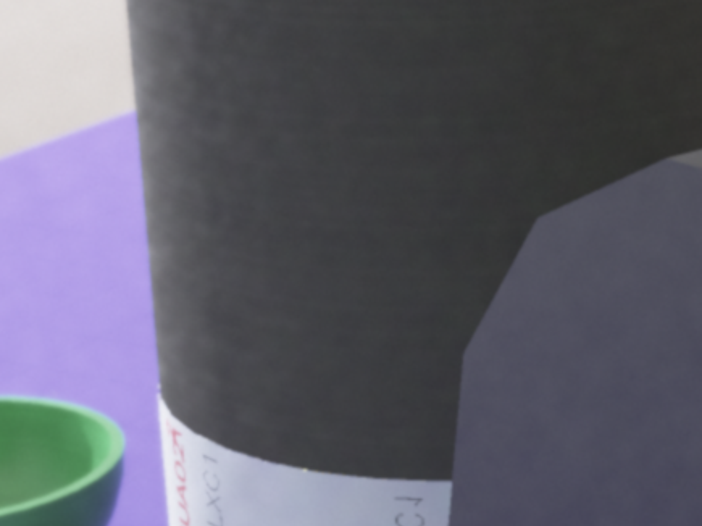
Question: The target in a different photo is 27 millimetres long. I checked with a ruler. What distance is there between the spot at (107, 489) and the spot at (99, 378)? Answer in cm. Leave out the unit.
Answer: 17.9

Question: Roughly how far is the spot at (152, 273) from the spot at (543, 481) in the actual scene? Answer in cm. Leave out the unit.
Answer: 9.7

